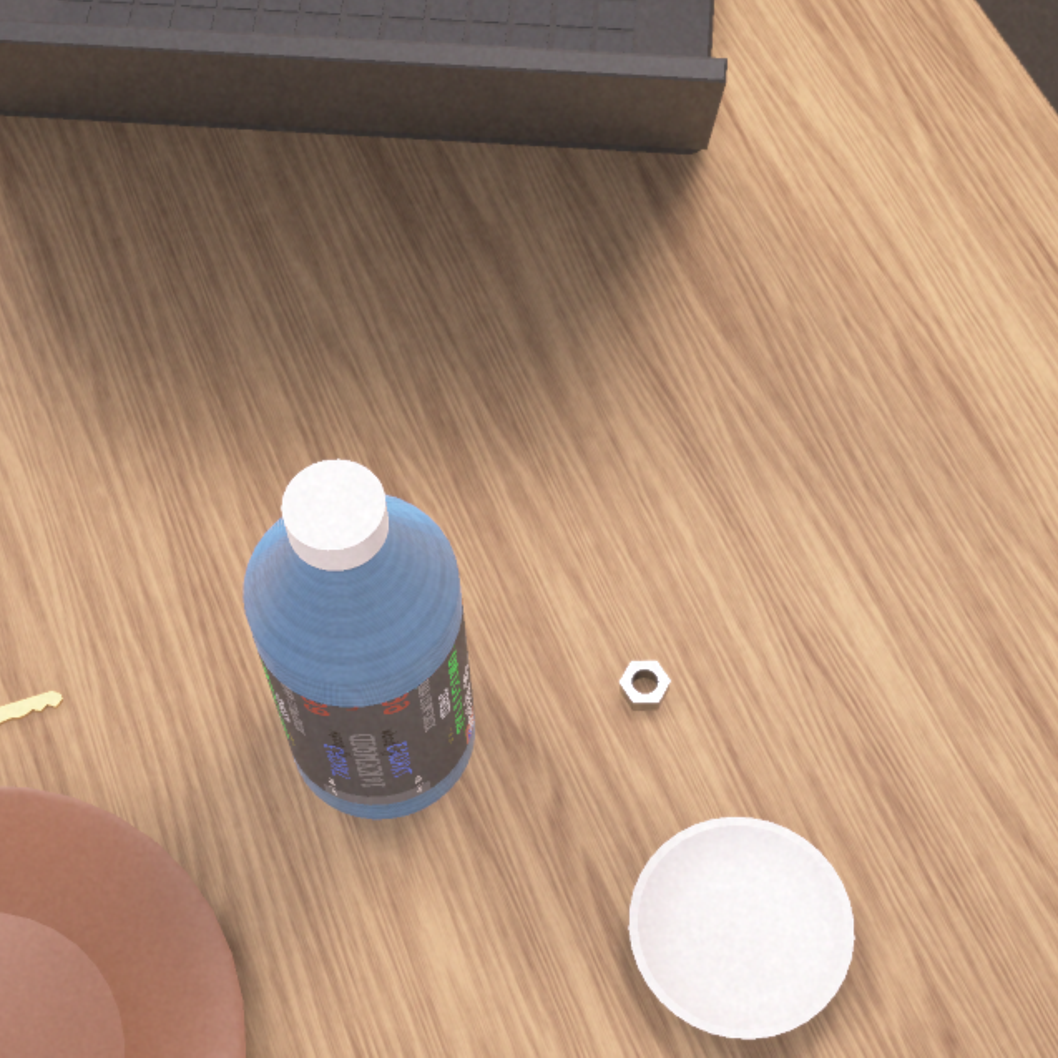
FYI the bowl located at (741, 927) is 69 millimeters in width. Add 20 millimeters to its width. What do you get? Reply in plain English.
Going by the figure you gave, it's 89 millimeters.
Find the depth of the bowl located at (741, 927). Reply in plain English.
The depth is 601 millimeters.
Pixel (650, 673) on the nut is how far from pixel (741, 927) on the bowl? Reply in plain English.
I get 91 millimeters.
